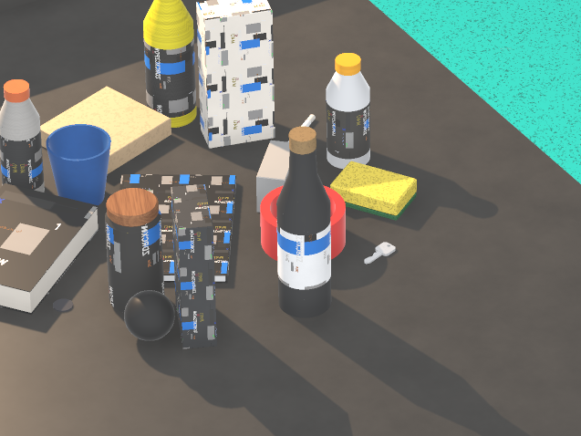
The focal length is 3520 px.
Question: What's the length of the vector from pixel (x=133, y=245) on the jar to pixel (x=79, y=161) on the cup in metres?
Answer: 0.2

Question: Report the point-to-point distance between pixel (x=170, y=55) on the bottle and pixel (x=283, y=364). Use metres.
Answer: 0.5

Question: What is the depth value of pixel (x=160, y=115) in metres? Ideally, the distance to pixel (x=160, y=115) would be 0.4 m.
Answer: 4.3

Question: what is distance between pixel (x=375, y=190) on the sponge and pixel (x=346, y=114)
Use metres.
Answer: 0.1

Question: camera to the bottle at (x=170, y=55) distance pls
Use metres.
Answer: 4.2

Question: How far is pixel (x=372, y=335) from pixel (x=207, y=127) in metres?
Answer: 0.4

